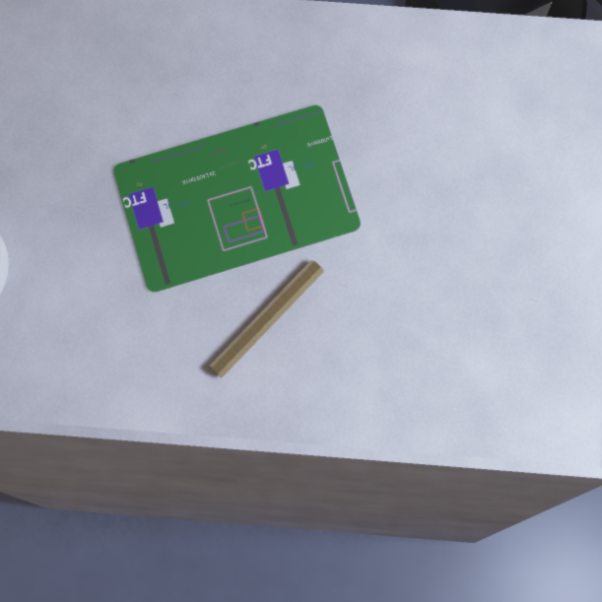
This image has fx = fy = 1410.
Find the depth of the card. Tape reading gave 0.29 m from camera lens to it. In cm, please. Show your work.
Distance from the camera ~ 29.0 cm (your figure)
No estimate is needed, so the answer is 29.0 cm.
